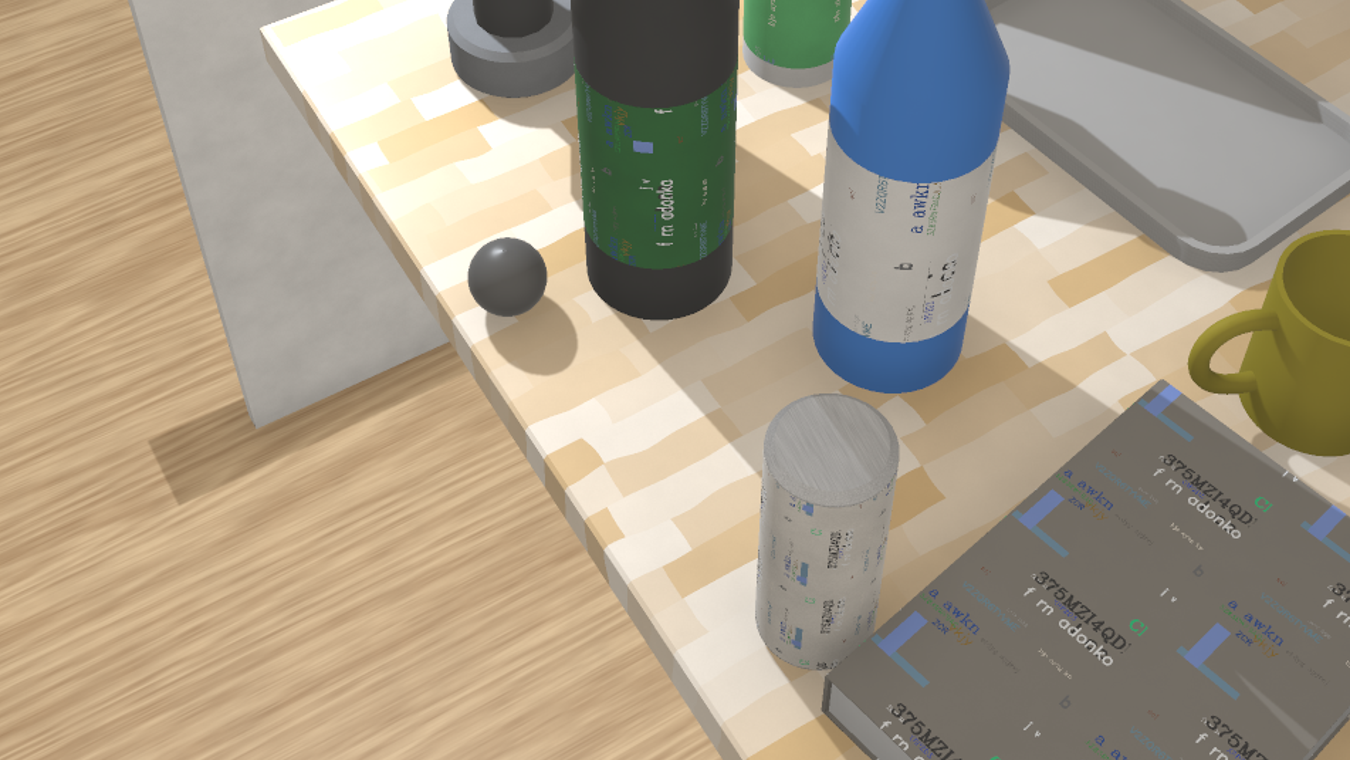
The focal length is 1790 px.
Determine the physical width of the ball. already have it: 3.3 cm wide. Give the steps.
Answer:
Physical span = 3.3 cm (your figure)
Answer: 3.3 cm
